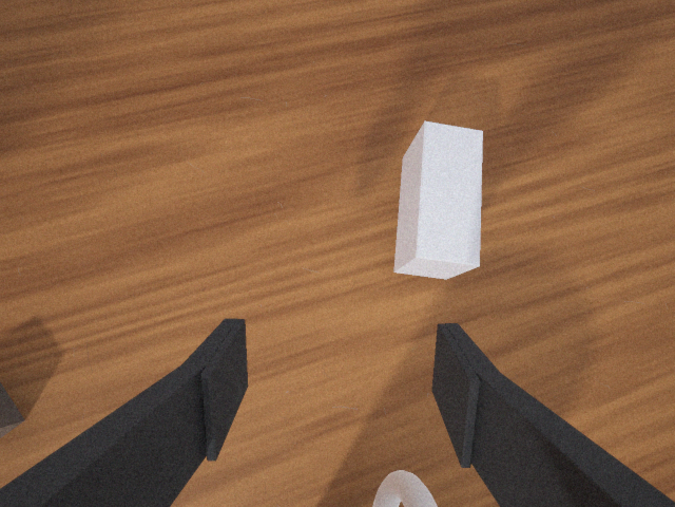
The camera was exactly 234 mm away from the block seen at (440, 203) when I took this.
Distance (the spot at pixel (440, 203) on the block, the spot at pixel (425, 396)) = 131 mm.
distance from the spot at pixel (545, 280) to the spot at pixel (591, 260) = 44 mm.
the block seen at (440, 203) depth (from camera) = 234 mm.
